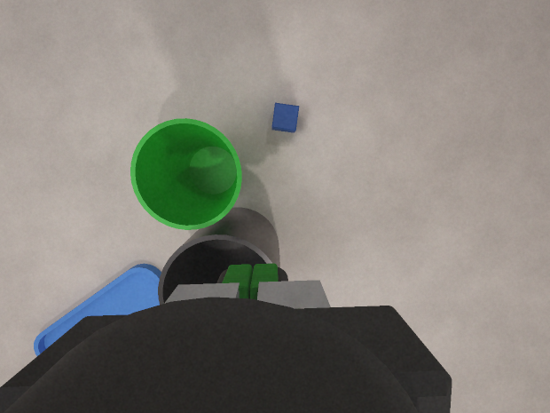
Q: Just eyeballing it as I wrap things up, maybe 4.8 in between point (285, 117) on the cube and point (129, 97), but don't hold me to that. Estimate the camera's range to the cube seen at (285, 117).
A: 9.6 in
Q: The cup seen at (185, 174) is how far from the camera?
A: 10.2 in
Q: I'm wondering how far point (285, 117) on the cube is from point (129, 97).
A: 5.5 in
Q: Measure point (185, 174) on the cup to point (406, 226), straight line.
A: 8.3 in
